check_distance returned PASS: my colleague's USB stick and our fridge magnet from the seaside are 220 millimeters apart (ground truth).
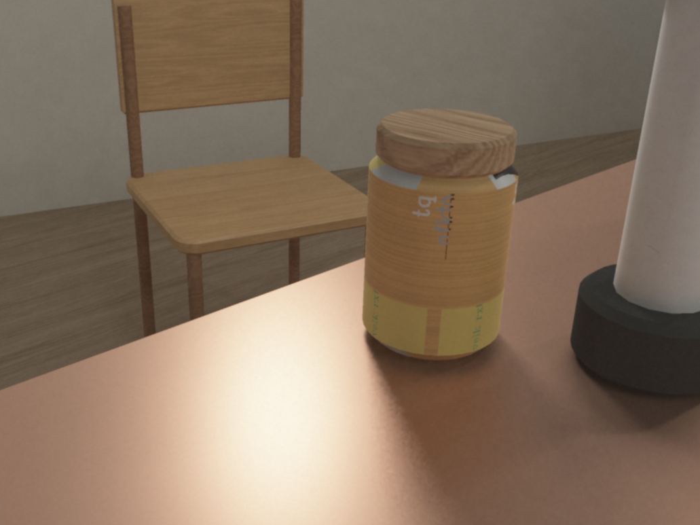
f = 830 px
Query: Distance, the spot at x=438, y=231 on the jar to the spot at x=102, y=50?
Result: roughly 2651 millimeters
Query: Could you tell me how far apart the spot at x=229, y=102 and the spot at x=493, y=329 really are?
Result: roughly 1563 millimeters
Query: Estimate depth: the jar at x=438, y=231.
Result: roughly 351 millimeters
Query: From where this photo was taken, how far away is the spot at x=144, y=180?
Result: roughly 1799 millimeters
